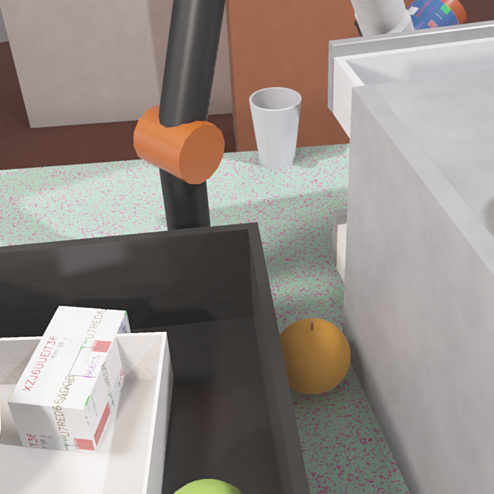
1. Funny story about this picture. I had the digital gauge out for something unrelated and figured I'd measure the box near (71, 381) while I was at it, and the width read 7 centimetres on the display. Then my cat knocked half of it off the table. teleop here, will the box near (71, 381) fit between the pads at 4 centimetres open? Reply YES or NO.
NO
